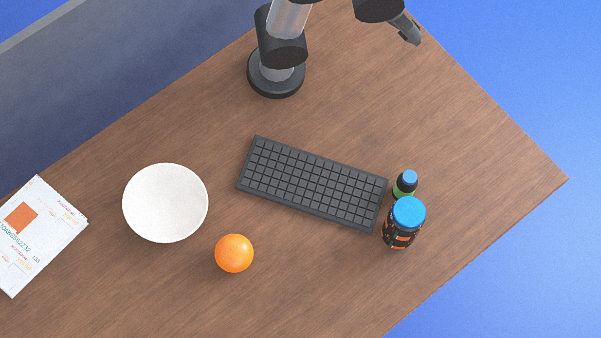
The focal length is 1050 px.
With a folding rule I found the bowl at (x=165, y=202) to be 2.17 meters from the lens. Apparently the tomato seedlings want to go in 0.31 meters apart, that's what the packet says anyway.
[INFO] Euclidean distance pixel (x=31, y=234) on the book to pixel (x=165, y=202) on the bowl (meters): 0.27
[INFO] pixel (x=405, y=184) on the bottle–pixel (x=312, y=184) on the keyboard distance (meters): 0.19
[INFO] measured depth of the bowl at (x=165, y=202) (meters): 2.17
